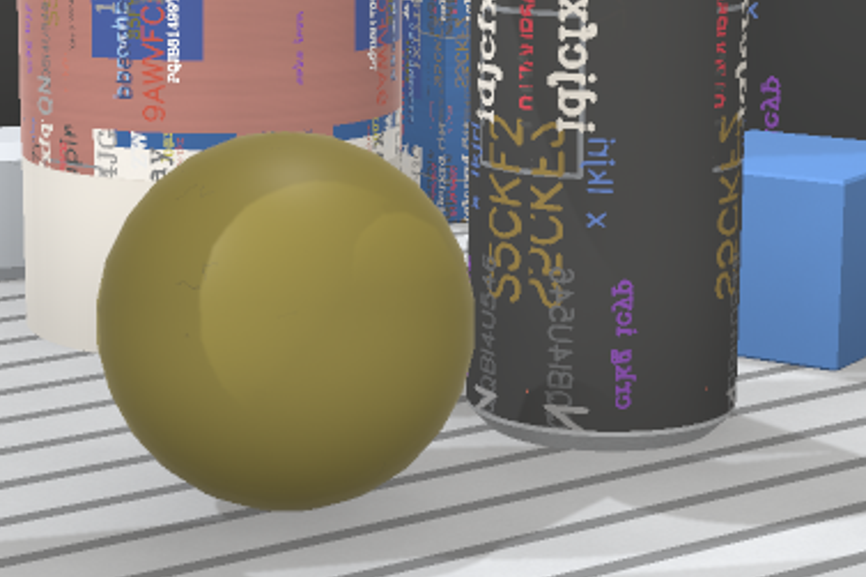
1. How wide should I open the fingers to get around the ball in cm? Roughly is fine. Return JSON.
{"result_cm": 7}
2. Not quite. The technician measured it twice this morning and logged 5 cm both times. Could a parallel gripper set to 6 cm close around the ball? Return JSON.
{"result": true}
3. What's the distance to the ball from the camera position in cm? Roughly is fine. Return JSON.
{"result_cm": 33}
